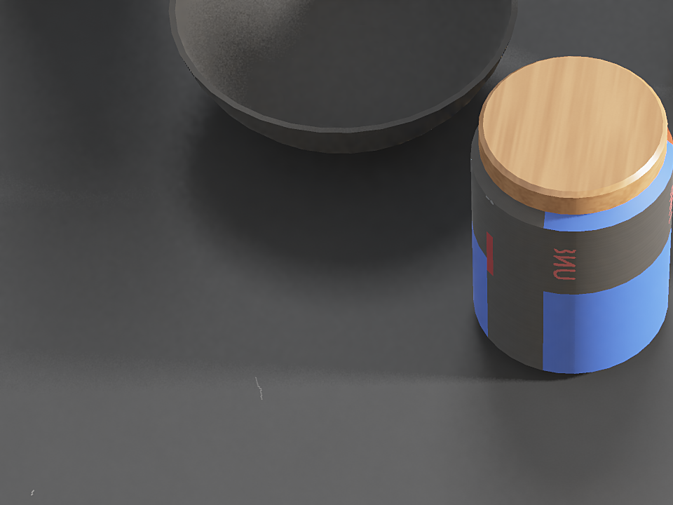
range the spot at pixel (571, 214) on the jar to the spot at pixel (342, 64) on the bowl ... 0.24 meters
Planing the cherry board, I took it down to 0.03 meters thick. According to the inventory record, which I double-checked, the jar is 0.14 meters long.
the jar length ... 0.14 meters
